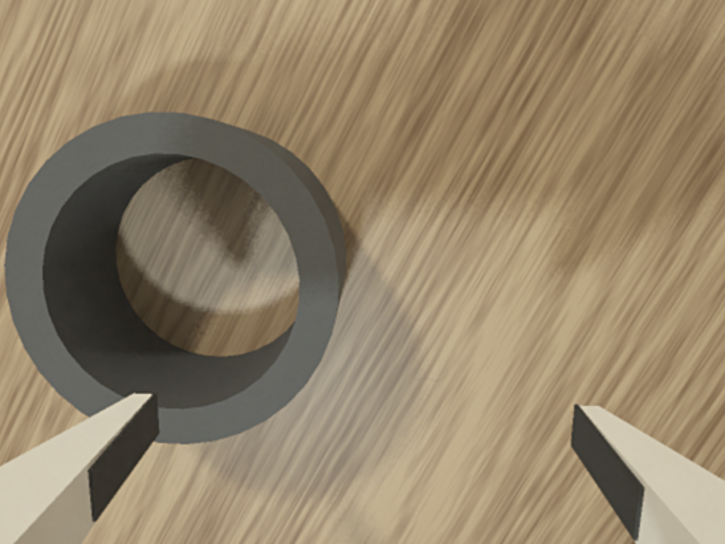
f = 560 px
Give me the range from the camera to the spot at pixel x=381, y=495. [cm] Its depth is about 22.6 centimeters.
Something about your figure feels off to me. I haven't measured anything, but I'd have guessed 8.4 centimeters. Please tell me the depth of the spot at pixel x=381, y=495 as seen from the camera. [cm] Roughly 22.6 centimeters.
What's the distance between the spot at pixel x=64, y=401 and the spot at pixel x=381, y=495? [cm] Roughly 13.1 centimeters.
